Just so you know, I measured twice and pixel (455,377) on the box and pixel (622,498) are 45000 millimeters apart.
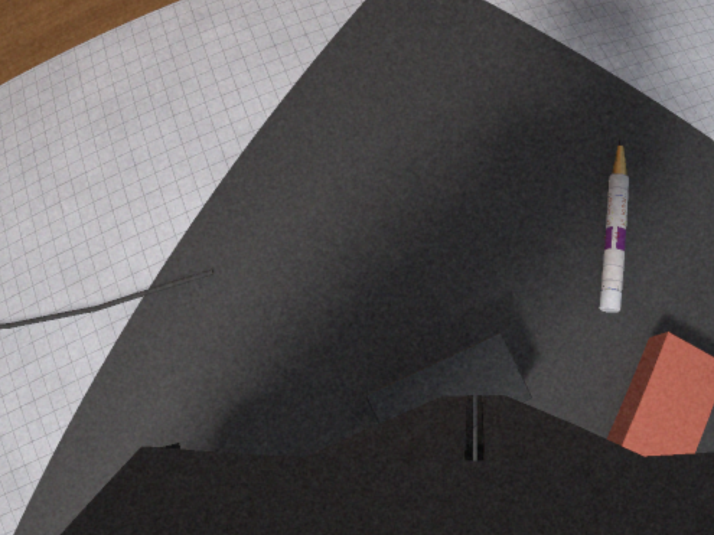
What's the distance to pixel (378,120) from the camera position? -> 422 millimeters
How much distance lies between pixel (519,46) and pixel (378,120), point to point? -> 125 millimeters
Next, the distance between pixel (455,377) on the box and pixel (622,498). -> Roughly 265 millimeters. The 45000 millimeters figure must have the wrong number or unit.
